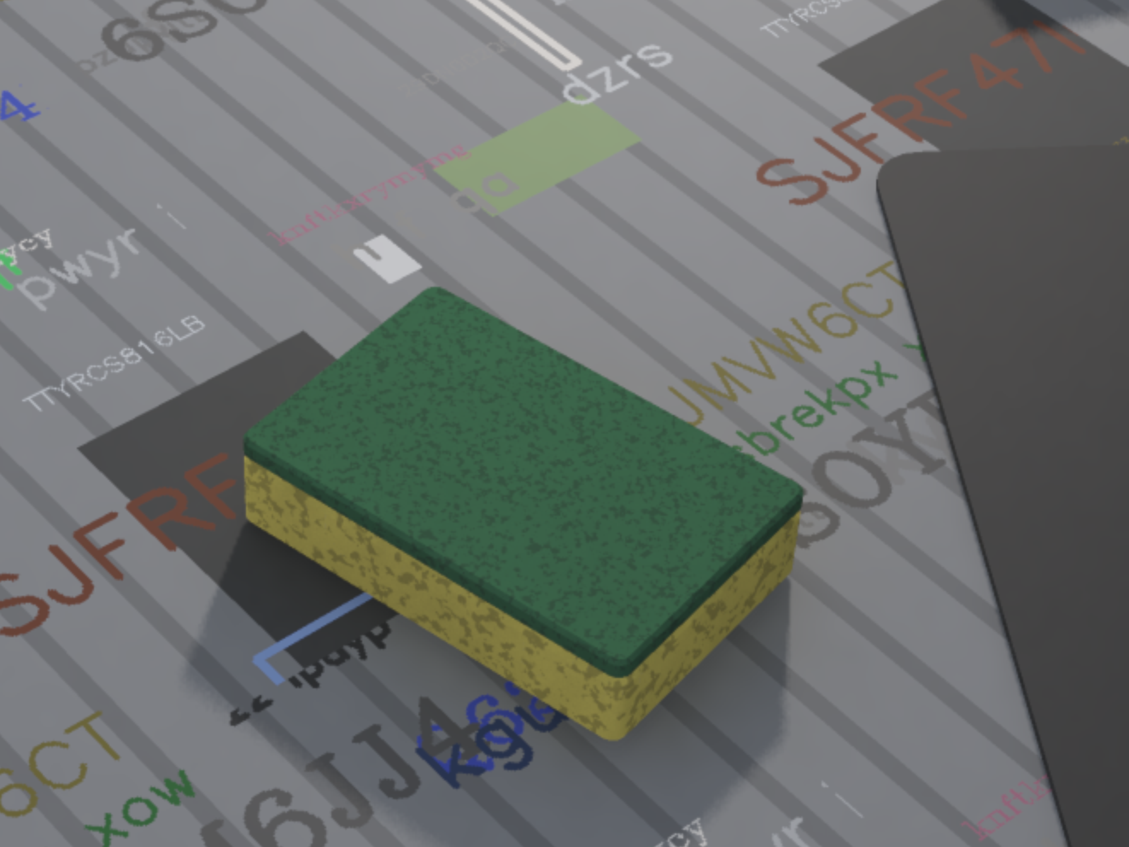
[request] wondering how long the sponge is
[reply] 114 millimeters
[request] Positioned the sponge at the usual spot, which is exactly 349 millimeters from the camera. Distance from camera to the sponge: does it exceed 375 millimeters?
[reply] no
